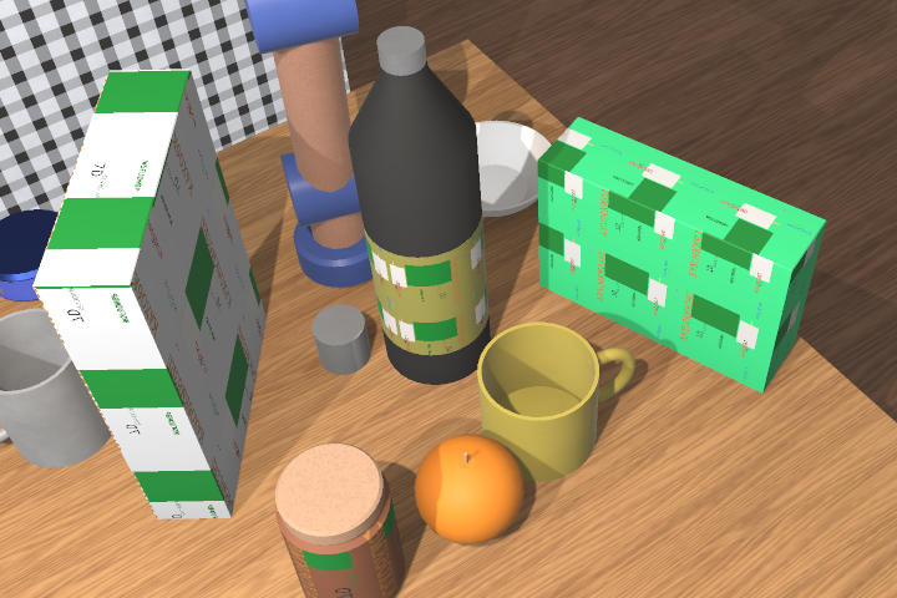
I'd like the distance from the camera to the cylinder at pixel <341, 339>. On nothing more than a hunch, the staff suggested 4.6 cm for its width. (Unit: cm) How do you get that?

Actual span ≈ 4.0 cm
Edge pixels: (316, 344), (366, 334)
Apparent span = √((366 - 316)² + (344 - 334)²) = 51 px
Focal length ≈ 1150 px
Depth = focal length × actual span / apparent span = 1150 × 4.0 / 51 = 90.2 cm
